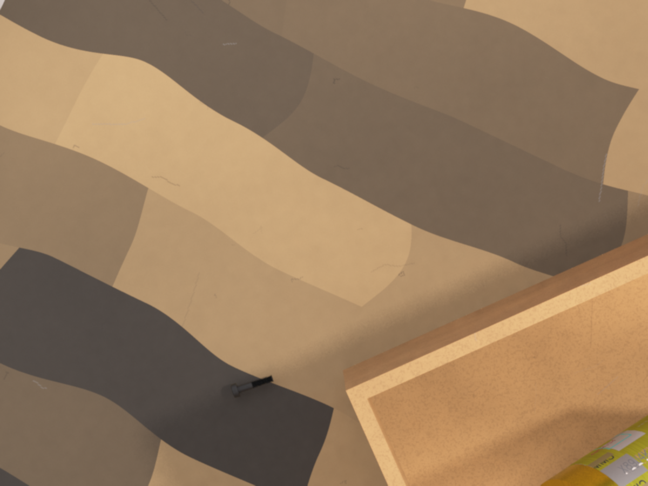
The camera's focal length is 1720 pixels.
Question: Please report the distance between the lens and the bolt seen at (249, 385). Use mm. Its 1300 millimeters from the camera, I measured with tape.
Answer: 1300 millimeters

